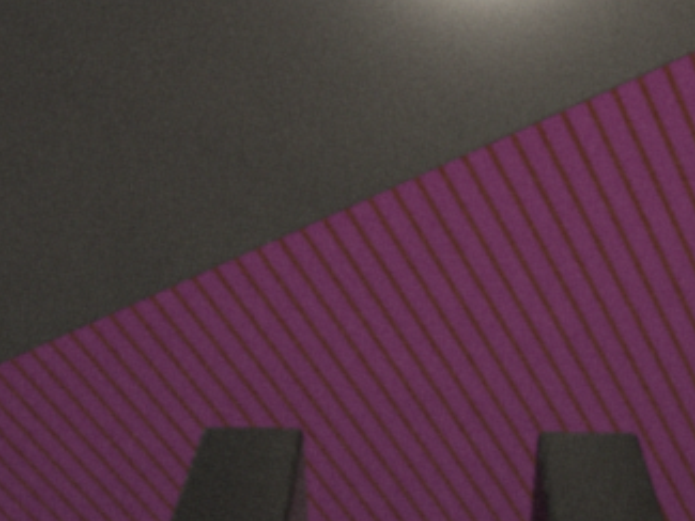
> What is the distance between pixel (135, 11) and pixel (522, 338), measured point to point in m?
1.077 m.
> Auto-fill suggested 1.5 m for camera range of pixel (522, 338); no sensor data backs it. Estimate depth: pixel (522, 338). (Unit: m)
1.458 m.
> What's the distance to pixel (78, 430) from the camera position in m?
1.599 m.
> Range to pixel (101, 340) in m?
1.504 m.
